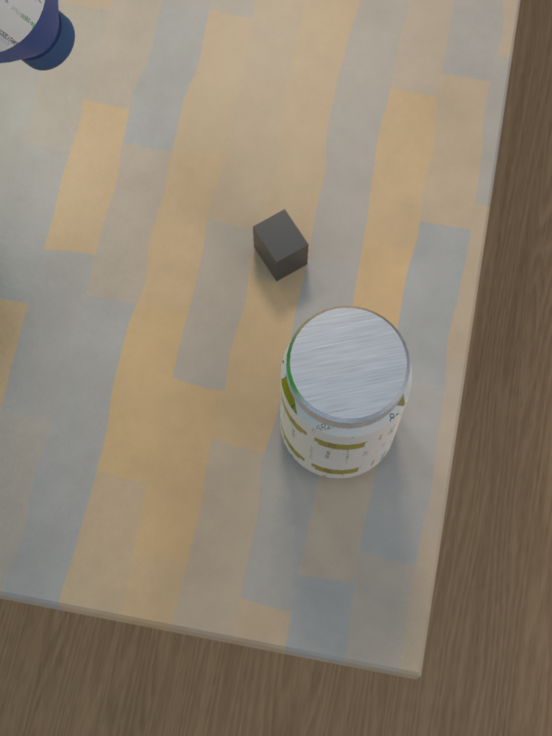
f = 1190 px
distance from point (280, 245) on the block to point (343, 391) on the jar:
0.161m
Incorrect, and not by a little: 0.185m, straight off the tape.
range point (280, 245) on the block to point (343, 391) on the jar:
0.185m
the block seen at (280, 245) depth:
0.88m
